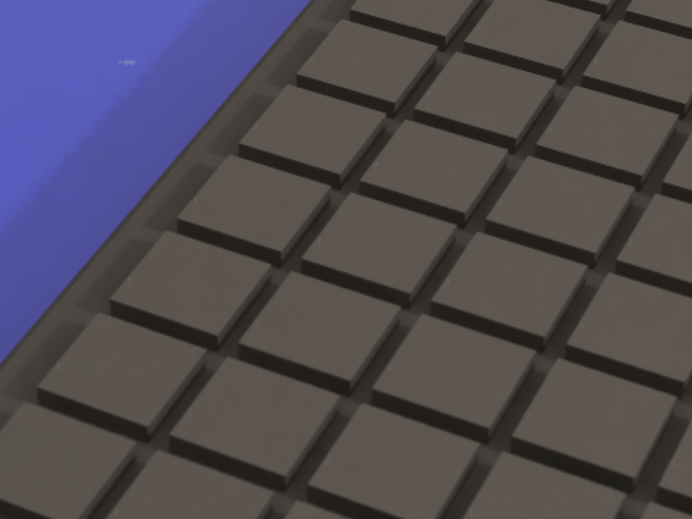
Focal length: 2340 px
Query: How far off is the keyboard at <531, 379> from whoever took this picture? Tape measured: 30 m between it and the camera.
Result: It looks closer to 30.4cm, so I'd double-check that 30 m.
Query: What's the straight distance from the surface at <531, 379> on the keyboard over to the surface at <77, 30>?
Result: 11.9cm
